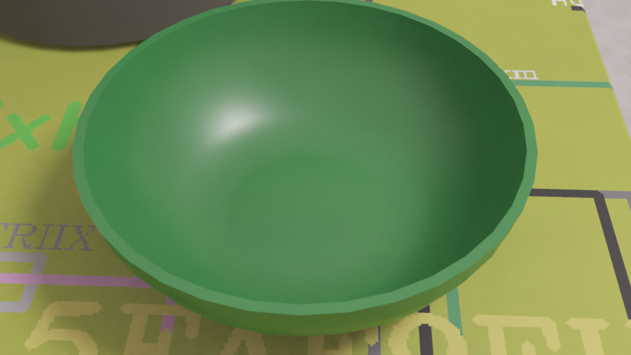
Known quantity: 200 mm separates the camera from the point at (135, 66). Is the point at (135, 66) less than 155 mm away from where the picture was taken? no
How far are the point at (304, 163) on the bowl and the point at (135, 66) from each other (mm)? 53
